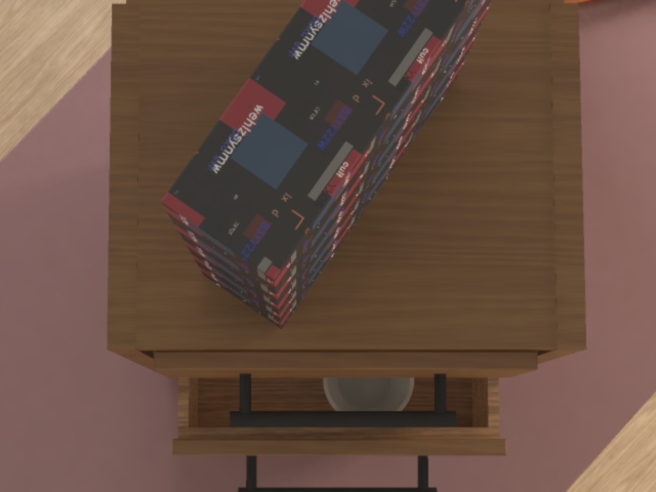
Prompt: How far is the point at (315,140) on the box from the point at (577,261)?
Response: roughly 0.346 m

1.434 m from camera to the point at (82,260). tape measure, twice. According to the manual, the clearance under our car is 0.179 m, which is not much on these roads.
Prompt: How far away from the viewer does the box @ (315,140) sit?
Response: The camera is 0.662 m from the box @ (315,140).

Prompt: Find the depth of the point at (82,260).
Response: From what you told me, 1.434 m.

